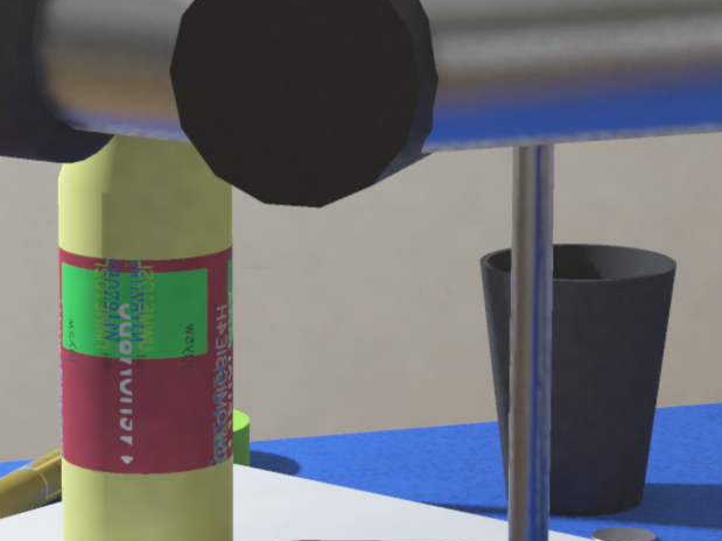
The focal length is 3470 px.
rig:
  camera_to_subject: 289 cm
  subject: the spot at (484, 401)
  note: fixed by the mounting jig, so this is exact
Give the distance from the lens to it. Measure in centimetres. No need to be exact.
289 cm
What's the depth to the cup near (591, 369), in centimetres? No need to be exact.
about 99 cm
